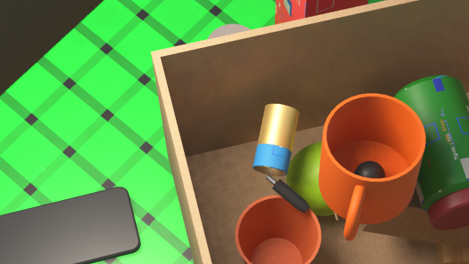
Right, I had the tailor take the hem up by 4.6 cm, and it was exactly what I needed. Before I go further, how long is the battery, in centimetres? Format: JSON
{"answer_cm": 6.5}
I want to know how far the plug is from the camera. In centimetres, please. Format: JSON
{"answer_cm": 111.3}
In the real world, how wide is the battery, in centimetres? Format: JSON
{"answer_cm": 3.2}
